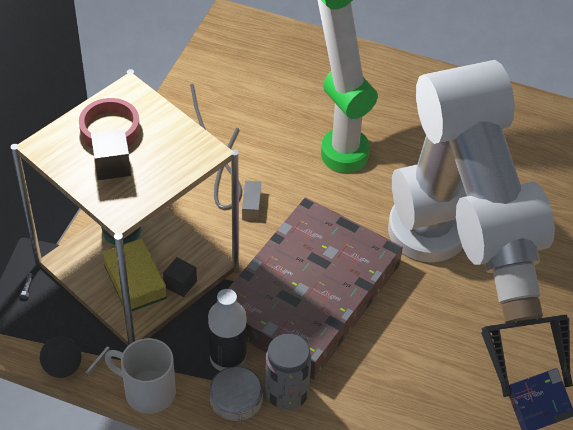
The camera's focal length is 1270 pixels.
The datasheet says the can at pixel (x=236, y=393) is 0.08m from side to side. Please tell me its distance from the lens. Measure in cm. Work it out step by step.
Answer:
Real size ≈ 8.0 cm, as given
Opposite edges: (209, 393), (262, 393)
Apparent size = 262 - 209 = 53 px
Depth = focal length * real size / apparent size = 1270 * 8.0 / 53 = 191.7 cm
